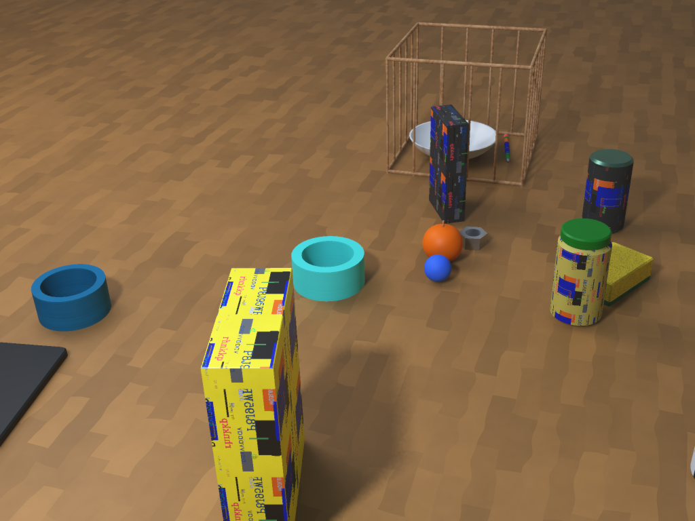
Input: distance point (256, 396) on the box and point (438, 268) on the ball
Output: around 544 mm
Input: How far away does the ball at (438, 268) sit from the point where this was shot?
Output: around 1195 mm
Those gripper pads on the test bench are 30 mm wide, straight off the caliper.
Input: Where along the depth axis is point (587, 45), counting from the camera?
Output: around 2225 mm
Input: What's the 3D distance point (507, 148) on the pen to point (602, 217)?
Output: around 353 mm
